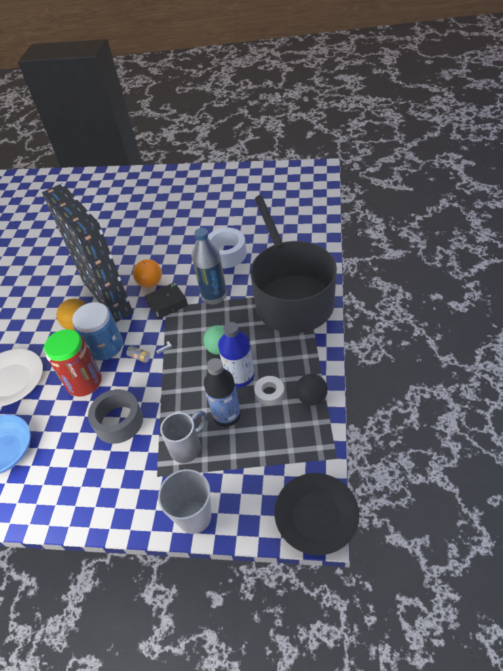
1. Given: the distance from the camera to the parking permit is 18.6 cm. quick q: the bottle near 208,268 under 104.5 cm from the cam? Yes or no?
no
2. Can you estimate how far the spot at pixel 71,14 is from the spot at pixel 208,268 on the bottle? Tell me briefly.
Just about 331.1 cm.
